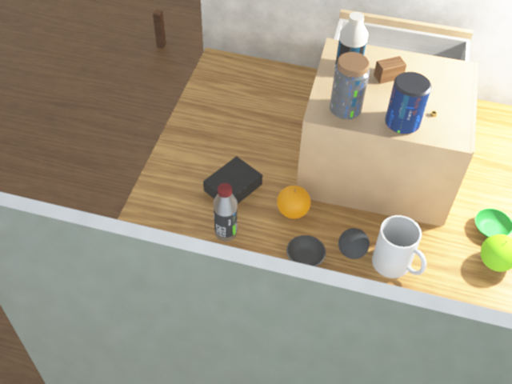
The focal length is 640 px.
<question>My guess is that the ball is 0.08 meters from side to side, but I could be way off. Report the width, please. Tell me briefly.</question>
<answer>Just about 0.06 meters.</answer>
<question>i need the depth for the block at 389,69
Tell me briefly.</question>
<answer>It's 1.39 meters away.</answer>
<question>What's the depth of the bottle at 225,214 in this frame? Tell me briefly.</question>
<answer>Close to 1.37 meters.</answer>
